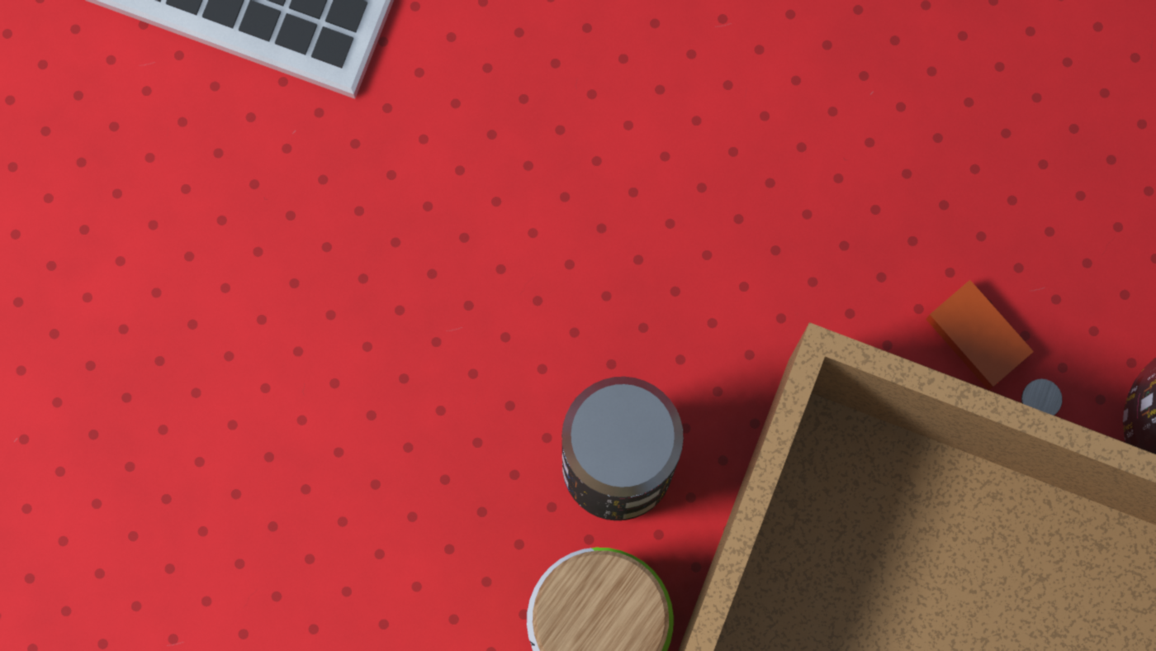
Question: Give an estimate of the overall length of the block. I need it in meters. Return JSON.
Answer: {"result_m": 0.05}

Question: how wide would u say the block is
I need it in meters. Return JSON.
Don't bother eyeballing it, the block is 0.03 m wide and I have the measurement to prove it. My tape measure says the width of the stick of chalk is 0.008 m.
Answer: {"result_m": 0.03}

